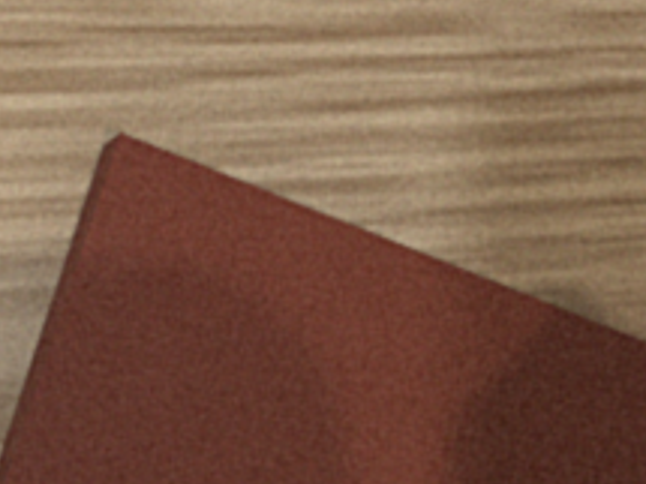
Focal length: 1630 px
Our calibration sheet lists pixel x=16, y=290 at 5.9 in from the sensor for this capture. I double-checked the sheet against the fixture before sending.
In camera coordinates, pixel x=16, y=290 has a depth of 5.9 in.
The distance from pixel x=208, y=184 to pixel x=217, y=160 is 0.3 in.
